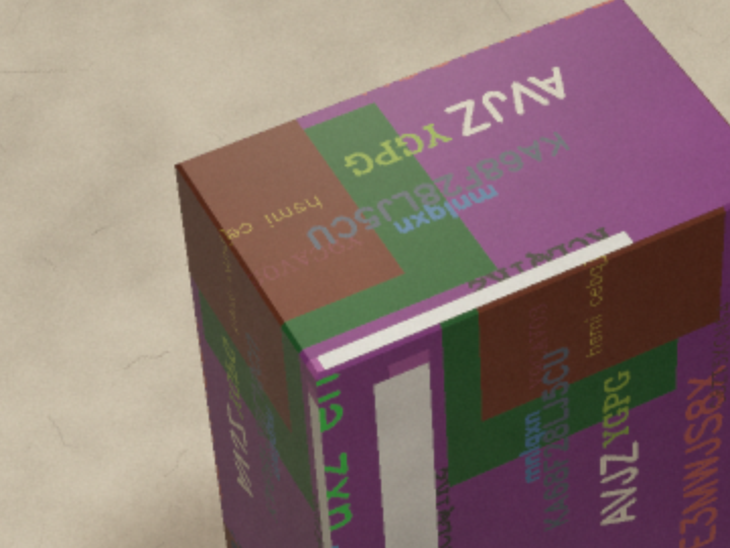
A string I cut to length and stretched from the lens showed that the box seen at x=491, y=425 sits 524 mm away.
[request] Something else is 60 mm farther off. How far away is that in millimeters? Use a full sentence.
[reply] It works out to 584 mm.
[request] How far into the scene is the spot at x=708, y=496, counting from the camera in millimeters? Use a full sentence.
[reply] The spot at x=708, y=496 has a depth from the camera of 573 mm.
